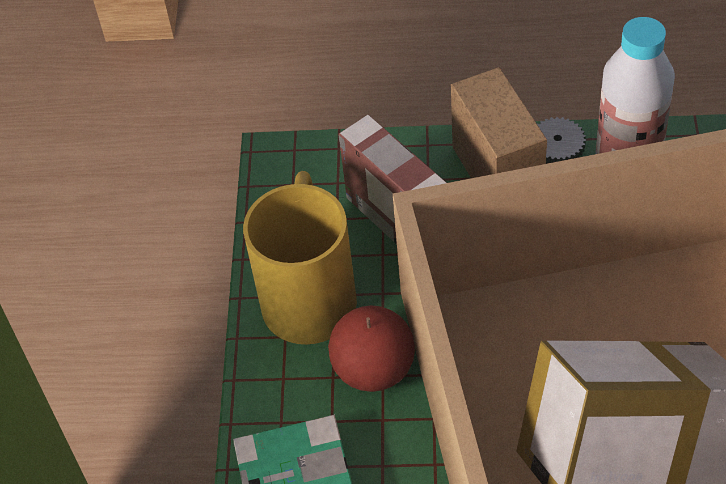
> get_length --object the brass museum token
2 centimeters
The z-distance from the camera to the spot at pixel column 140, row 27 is 227 centimeters.
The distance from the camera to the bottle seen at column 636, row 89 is 103 centimeters.
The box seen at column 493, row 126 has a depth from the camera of 106 centimeters.
